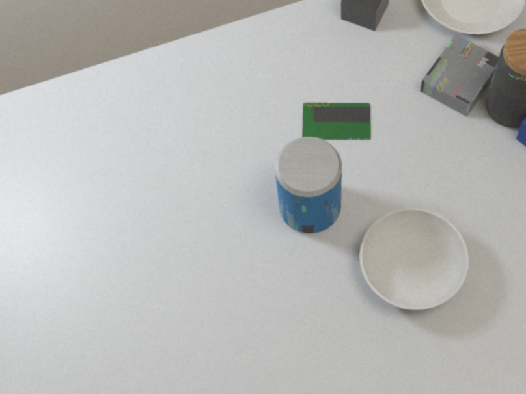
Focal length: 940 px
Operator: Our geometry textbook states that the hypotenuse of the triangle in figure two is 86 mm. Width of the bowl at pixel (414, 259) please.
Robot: About 120 mm
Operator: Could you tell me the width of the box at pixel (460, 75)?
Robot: About 72 mm
